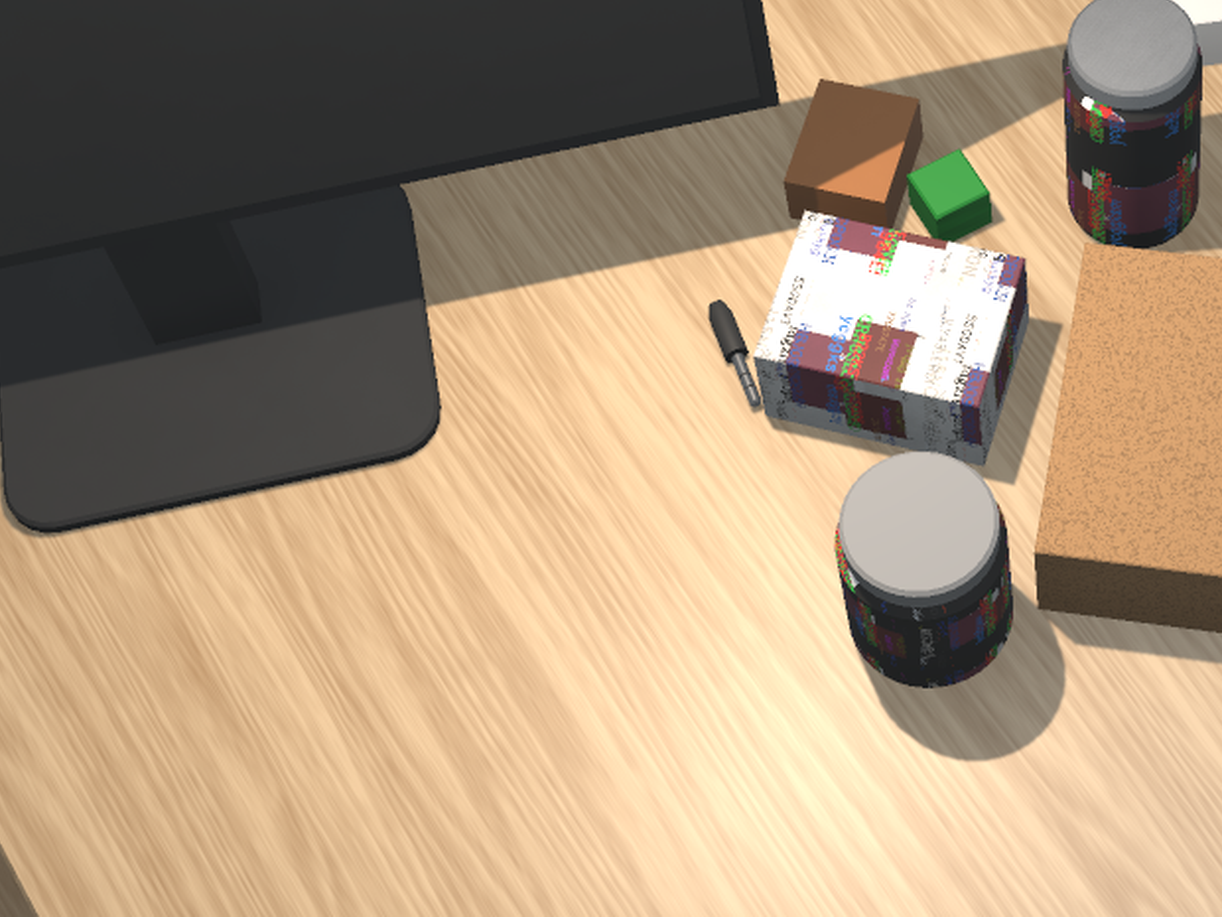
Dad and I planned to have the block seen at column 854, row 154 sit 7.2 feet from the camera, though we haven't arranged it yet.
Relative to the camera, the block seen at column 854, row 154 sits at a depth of 5.4 feet.
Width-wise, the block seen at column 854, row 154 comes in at 0.2 feet.
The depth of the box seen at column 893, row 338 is 5.1 feet.
